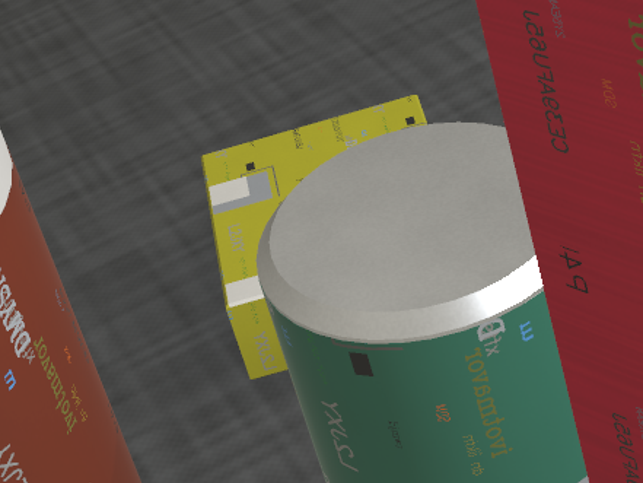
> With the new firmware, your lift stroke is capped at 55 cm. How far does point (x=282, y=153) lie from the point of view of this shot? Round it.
About 62 cm from the camera.
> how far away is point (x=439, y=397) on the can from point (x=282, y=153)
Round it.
roughly 21 cm
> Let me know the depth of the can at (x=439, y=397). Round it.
Roughly 42 cm from the viewpoint.
